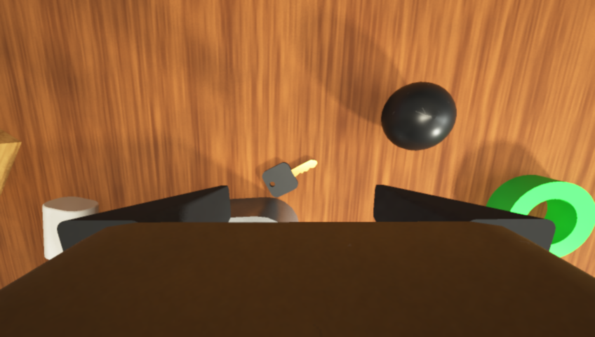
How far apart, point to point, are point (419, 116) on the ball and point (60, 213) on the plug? roughly 23.7cm
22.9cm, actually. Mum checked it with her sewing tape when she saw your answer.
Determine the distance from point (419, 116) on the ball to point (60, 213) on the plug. 22.9cm
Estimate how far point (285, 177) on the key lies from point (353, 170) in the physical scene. roughly 4.8cm
